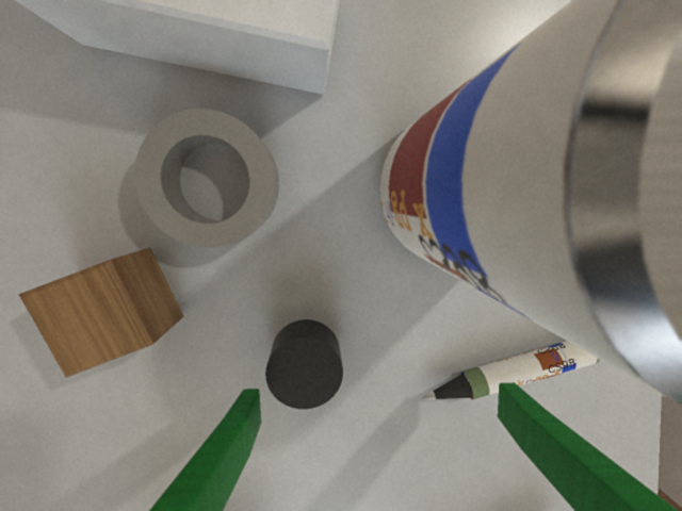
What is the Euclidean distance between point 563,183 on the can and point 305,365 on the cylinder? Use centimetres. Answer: Around 12.2cm, point to point.
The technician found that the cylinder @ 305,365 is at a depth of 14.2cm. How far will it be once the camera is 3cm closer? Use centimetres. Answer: That would be 11.2cm.
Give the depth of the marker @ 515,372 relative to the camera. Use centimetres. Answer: That's 15.9cm.
